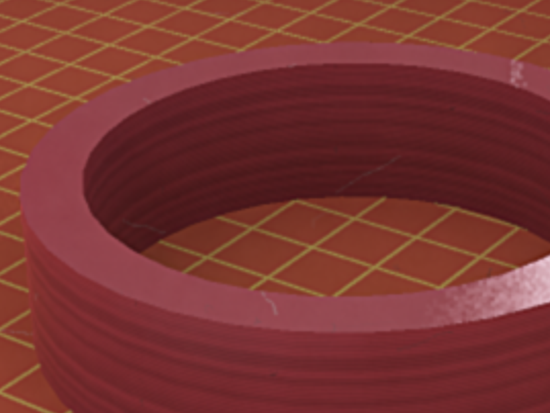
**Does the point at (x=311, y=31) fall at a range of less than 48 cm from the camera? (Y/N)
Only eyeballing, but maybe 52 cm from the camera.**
Y

